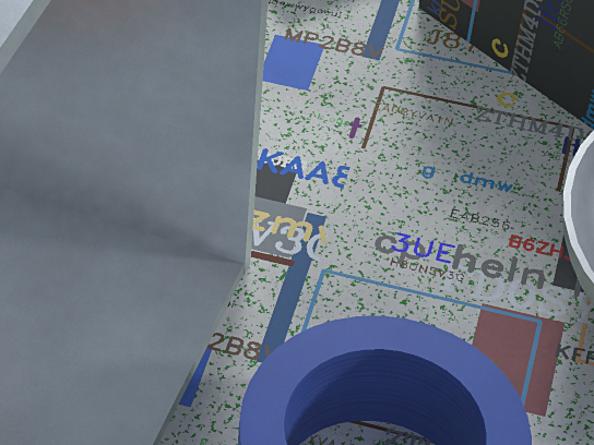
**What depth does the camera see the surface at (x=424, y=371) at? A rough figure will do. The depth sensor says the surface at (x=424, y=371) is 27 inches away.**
27 inches

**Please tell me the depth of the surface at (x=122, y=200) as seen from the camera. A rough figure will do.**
around 30 inches

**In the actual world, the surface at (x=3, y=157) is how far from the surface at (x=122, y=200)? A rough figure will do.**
around 2 inches

